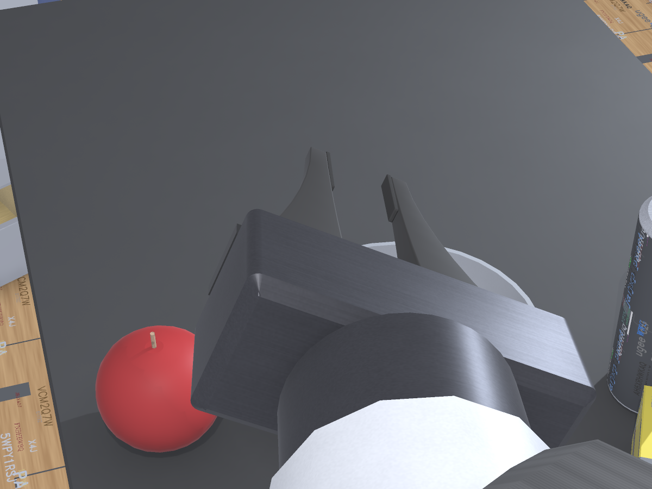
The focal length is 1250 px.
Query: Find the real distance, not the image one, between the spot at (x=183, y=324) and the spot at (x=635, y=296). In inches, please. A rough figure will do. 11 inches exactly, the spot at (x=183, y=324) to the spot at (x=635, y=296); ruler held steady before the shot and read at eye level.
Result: 11 inches.
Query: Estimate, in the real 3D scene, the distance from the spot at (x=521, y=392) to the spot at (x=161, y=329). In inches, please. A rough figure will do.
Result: 16 inches.
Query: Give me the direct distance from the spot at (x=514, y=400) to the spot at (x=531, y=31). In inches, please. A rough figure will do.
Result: 32 inches.
